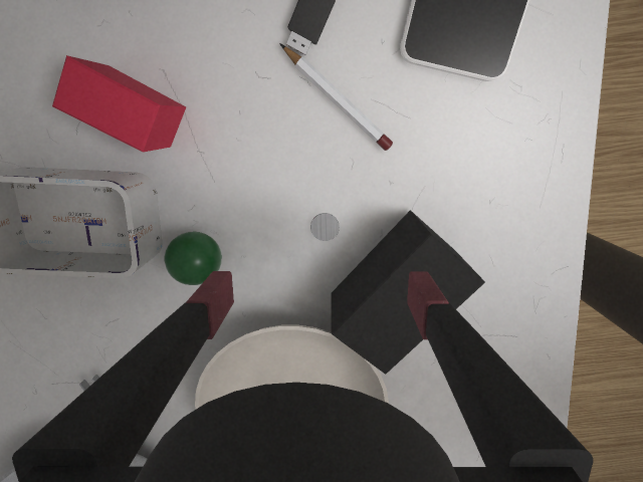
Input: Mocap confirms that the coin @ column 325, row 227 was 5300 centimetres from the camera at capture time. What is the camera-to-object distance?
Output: About 28.6 centimetres, going by the photo. Is 5300 centimetres a typo?
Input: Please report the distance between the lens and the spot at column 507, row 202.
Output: 27.8 centimetres
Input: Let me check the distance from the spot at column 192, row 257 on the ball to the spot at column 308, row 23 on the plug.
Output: 17.3 centimetres
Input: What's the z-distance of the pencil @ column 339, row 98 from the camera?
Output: 25.1 centimetres
